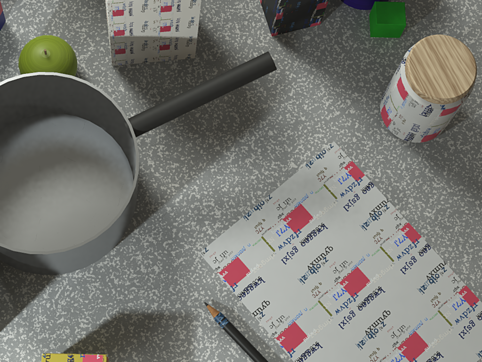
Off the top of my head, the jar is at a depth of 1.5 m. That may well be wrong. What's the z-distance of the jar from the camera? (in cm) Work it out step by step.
Actual size ≈ 8.2 cm
Endpoints: (398, 66), (457, 110)
Size in the image = sqrt((457 - 398)^2 + (110 - 66)^2) = 74 px
Focal length ≈ 1130 px
Depth = focal length * actual size / size in the image = 1130 * 8.2 / 74 = 125.2 cm
